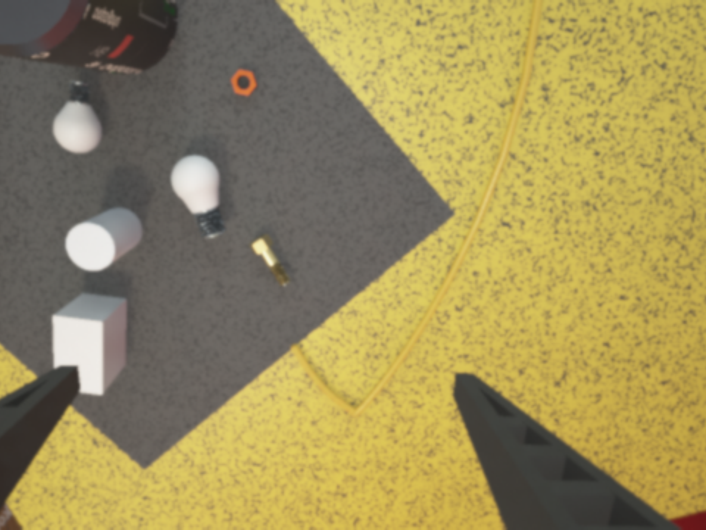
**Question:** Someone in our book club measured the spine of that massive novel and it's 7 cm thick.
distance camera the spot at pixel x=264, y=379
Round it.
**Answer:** 37 cm.

